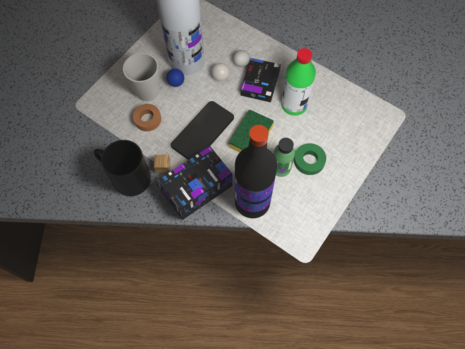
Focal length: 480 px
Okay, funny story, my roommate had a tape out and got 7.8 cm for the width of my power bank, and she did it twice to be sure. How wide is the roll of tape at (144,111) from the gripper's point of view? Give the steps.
Distance ≈ 109.0 cm
Endpoints: (134, 121), (159, 113)
Apparent size = √((159 - 134)² + (121 - 113)²) = 26 px
Real size = distance × apparent size / focal length = 109.0 × 26 / 480 = 5.9 cm
